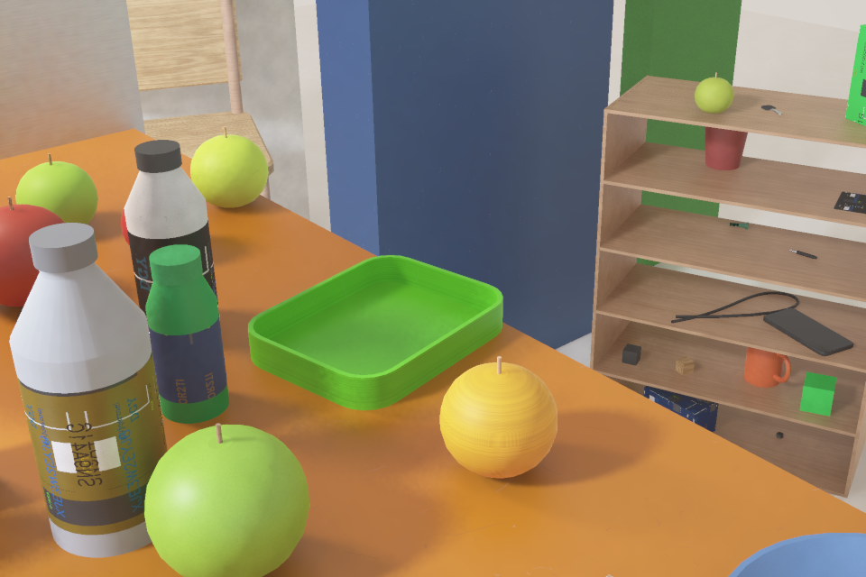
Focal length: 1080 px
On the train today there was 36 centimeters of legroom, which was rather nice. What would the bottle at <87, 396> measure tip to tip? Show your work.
Depth ≈ 54.4 cm
Edges: (55, 225), (126, 553)
Size in the image = √((126 - 55)² + (553 - 225)²) = 336 px
Actual size = depth × size in the image / focal length = 54.4 × 336 / 1080 = 16.9 cm
